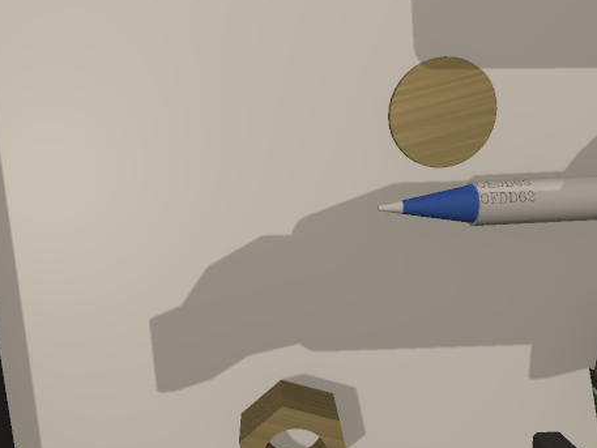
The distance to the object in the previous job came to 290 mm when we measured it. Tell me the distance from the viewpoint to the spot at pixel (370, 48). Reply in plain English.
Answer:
The depth is 127 mm.
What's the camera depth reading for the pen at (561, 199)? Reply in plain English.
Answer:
It's roughly 127 mm from the lens.
